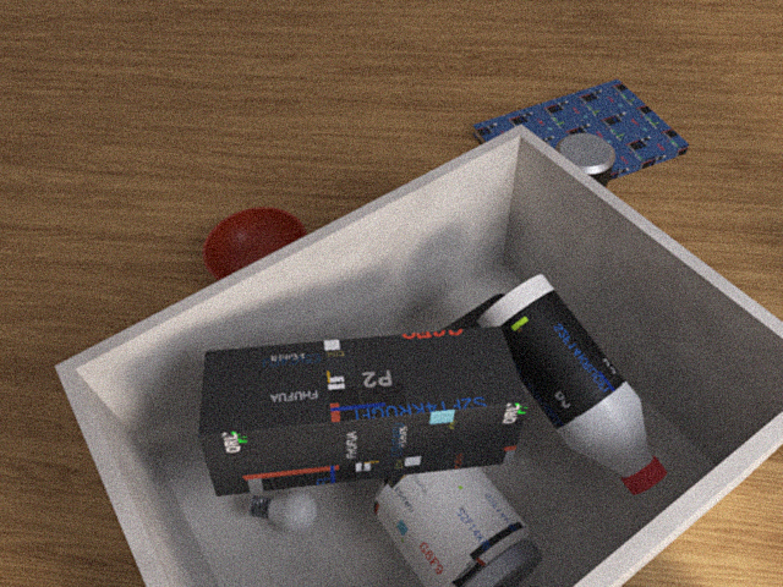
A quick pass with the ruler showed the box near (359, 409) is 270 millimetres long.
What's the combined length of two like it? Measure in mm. 540 millimetres
